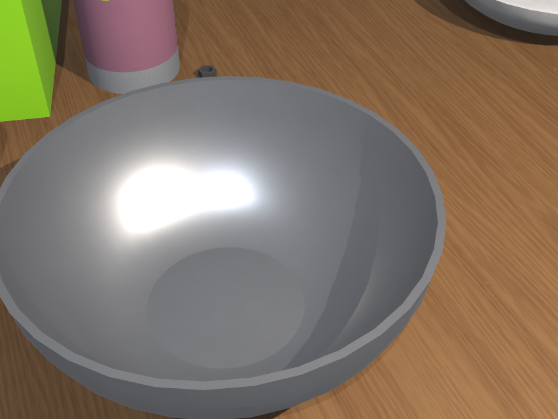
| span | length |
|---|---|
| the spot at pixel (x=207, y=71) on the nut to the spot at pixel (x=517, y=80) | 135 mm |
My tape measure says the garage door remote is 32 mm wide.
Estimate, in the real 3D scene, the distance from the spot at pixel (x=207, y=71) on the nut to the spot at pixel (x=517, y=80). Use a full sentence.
From the spot at pixel (x=207, y=71) on the nut to the spot at pixel (x=517, y=80) it is 135 mm.
